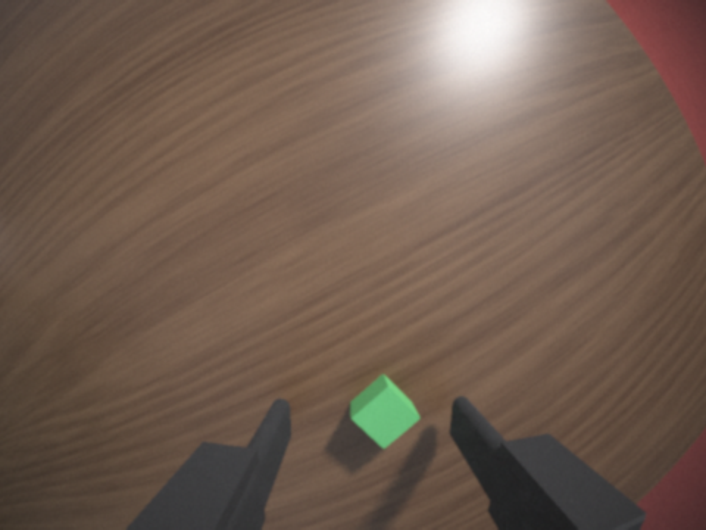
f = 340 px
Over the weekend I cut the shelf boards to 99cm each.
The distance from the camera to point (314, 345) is 16.2cm.
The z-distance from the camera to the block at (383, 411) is 13.9cm.
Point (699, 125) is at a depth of 96.9cm.
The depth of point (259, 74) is 16.9cm.
